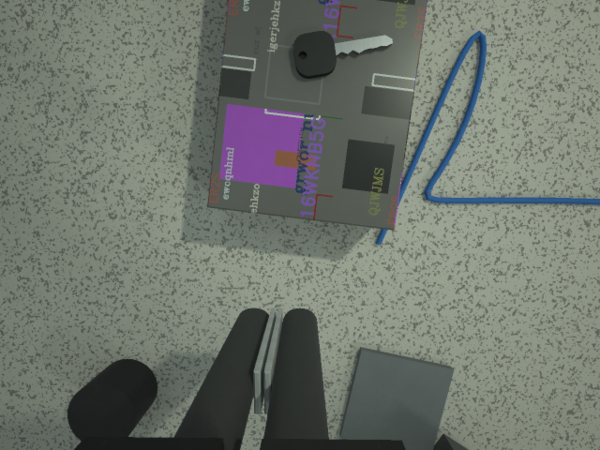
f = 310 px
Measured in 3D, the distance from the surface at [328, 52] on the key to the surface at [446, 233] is 0.133 m.
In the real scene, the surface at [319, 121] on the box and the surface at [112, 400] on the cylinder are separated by 0.197 m, point to point.
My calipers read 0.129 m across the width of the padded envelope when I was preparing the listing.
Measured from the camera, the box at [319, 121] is 0.154 m away.
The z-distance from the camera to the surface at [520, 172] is 0.198 m.
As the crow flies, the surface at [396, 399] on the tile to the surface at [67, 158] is 0.267 m.
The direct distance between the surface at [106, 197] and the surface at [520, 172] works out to 0.269 m.
